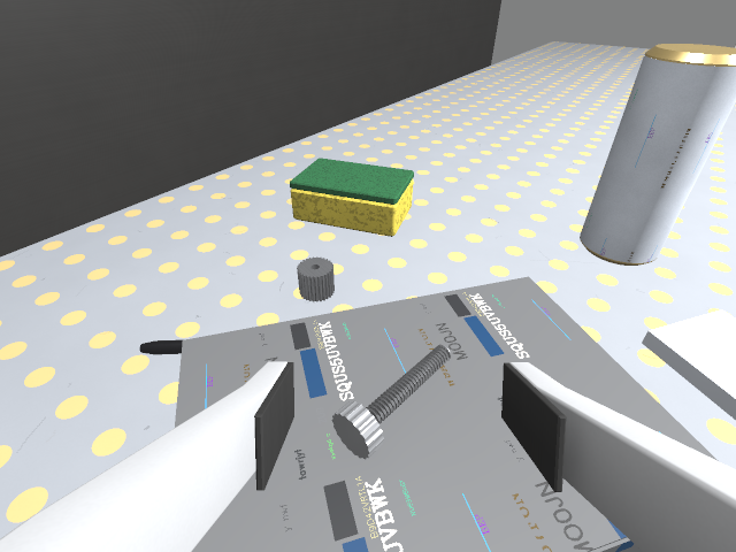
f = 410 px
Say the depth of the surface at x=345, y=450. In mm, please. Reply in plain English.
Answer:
The camera is 153 millimetres from the surface at x=345, y=450.
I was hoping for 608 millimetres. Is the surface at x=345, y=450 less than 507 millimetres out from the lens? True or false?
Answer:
true
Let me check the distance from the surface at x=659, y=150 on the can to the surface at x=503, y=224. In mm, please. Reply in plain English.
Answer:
119 millimetres or so.
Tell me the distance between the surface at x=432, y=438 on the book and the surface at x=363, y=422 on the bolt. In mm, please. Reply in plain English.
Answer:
Looks like 32 millimetres.
